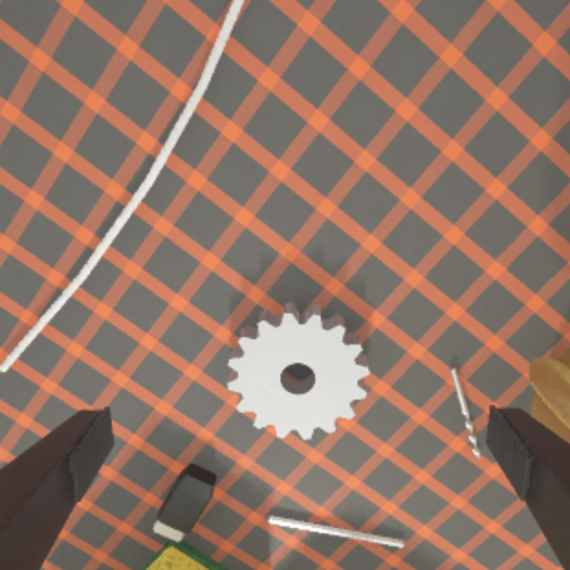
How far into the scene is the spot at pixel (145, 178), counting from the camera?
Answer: 202 millimetres
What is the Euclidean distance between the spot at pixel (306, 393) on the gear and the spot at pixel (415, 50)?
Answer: 140 millimetres
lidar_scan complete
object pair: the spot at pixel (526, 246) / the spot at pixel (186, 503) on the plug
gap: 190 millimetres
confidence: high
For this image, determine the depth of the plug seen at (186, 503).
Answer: 241 millimetres
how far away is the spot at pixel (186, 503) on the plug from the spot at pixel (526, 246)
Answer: 190 millimetres
